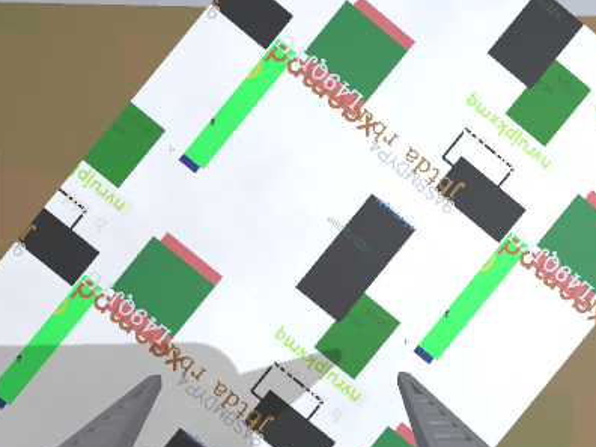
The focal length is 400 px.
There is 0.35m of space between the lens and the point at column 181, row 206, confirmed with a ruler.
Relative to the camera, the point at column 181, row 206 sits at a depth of 0.35m.
